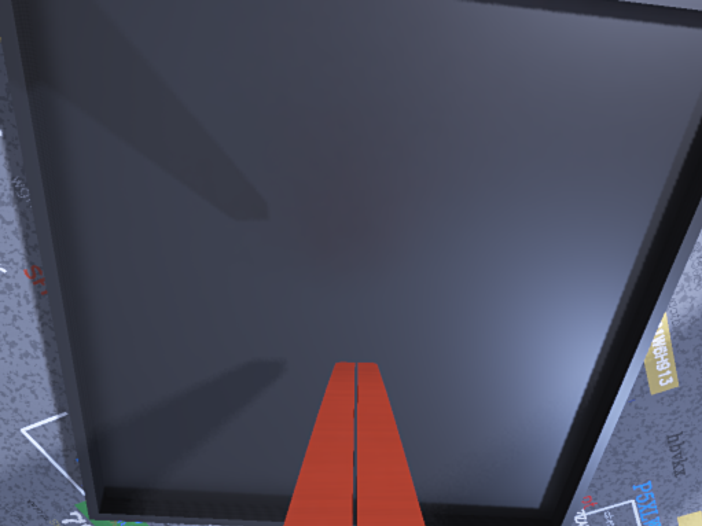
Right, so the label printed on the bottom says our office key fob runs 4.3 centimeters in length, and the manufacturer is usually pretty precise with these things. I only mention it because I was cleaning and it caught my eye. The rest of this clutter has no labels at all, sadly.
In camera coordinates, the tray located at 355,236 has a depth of 19.8 centimeters.
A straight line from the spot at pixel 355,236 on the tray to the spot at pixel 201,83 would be 7.7 centimeters long.
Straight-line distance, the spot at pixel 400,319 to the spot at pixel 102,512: 17.7 centimeters.
